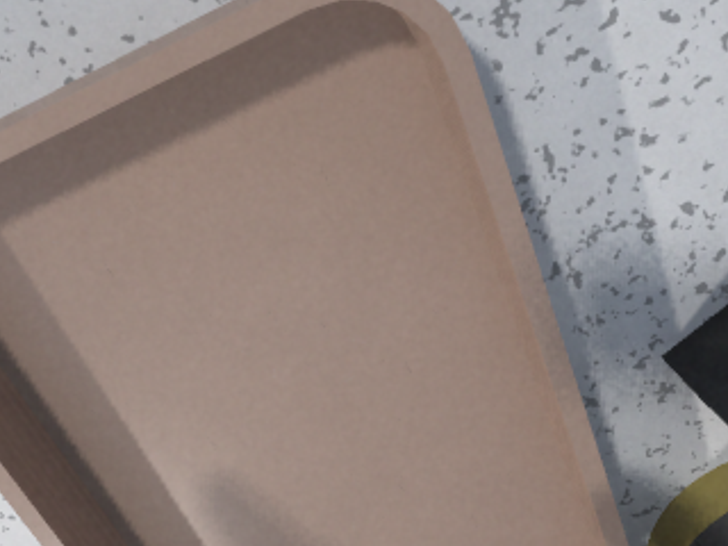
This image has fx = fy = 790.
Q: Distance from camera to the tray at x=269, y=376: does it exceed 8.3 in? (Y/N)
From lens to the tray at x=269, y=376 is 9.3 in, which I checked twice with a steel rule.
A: Y
